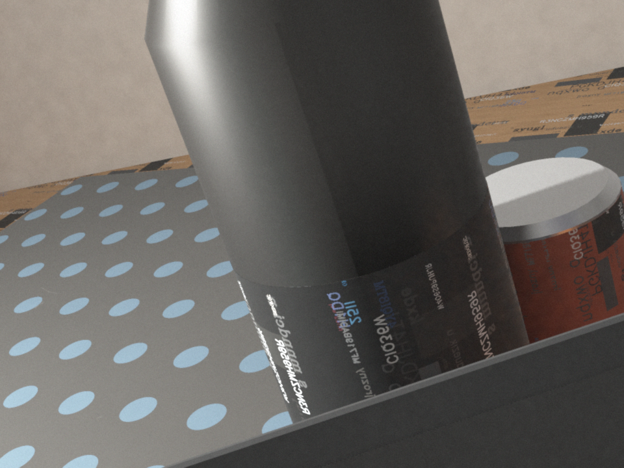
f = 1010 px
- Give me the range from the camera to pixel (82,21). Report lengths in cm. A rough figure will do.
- approx. 329 cm
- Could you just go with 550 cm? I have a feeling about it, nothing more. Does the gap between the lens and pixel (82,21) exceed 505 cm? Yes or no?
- no
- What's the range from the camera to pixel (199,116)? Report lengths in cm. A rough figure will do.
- approx. 29 cm
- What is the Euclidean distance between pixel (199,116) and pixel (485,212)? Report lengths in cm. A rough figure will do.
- approx. 9 cm
